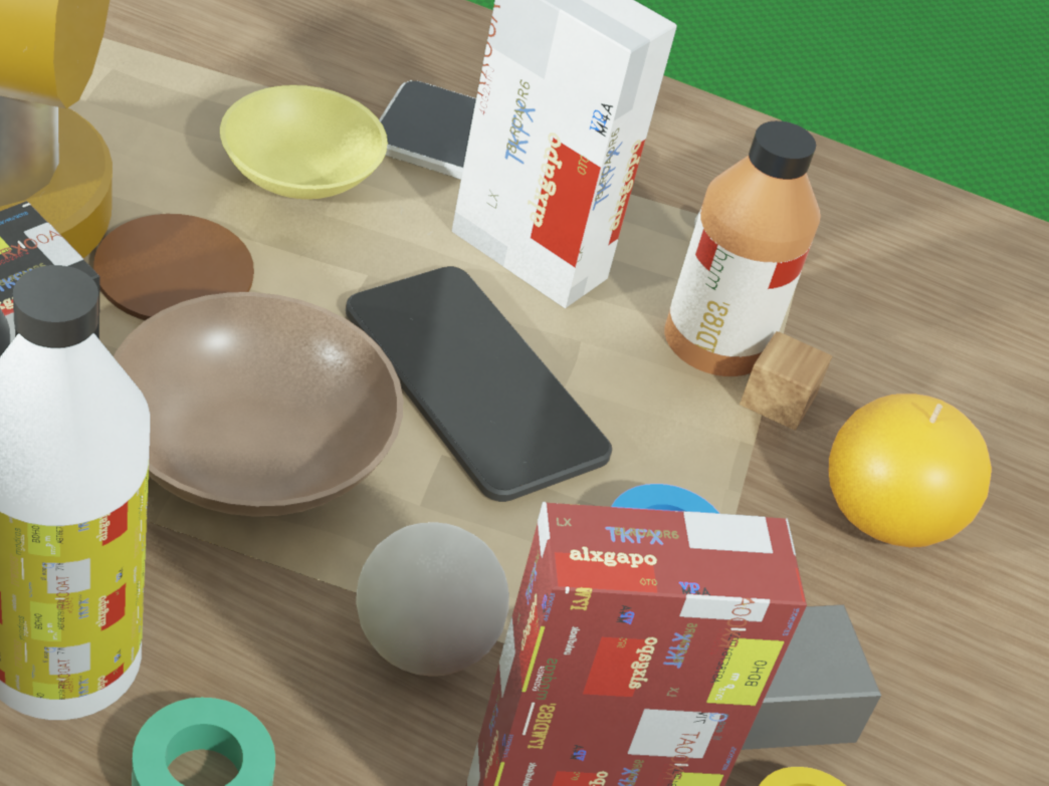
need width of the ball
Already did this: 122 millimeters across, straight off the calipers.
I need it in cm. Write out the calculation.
True size: about 12.2 cm (from the question)
So the width is 12.2 cm.
